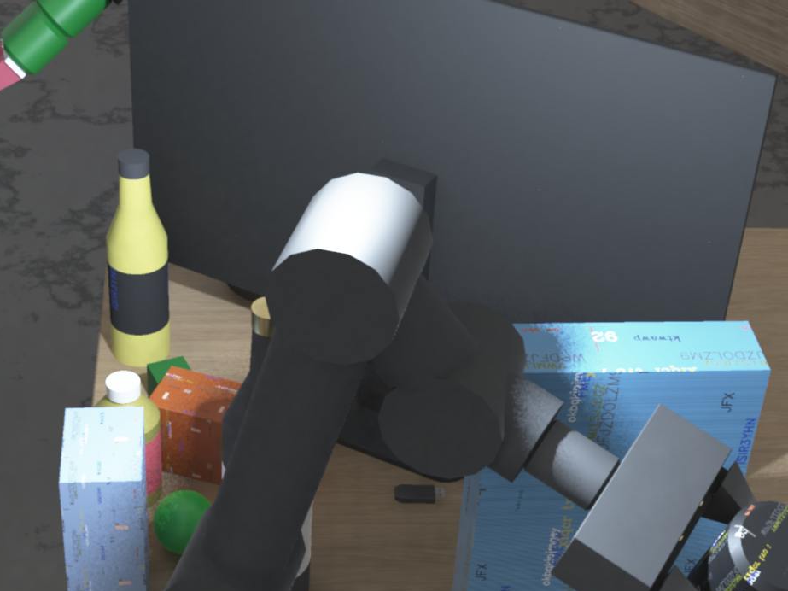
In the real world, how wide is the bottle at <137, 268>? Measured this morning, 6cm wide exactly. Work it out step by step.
Physical span = 6.0 cm (as stated)
Answer: 6.0 cm
